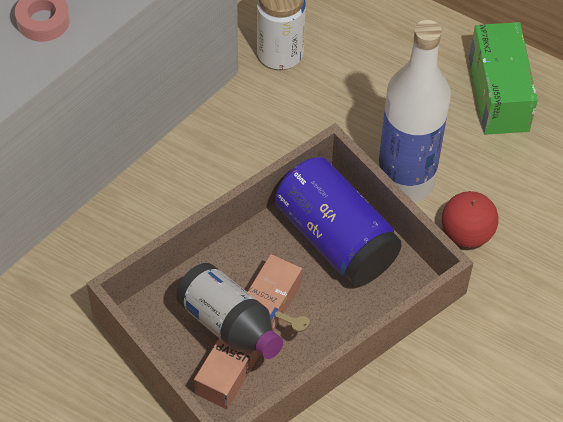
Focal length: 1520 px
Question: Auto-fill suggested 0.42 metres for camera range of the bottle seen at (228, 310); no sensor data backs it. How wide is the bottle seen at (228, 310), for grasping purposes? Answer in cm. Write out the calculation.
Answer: Depth ≈ 175.6 cm
Endpoints: (214, 334), (248, 294)
Size in pixels = √((248 - 214)² + (334 - 294)²) = 52 px
Real size = depth · size in pixels / focal length = 175.6 · 52 / 1520 = 6.0 cm
